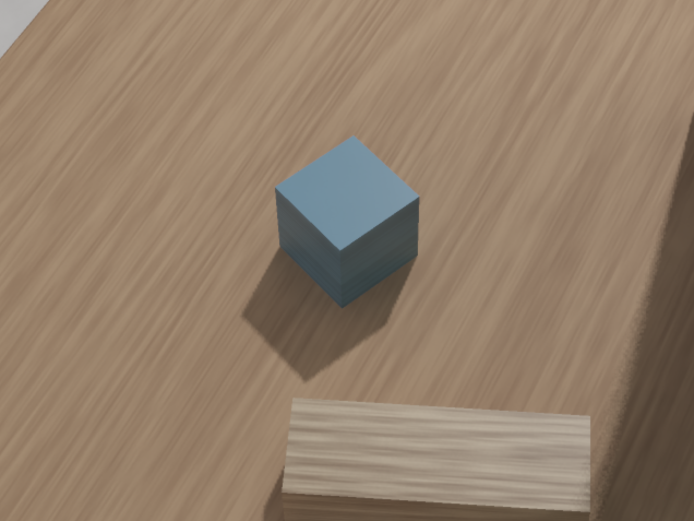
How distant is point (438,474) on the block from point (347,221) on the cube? About 7.9cm.
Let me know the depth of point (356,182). About 47.7cm.
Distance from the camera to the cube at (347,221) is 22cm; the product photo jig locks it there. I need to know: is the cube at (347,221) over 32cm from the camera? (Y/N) N.
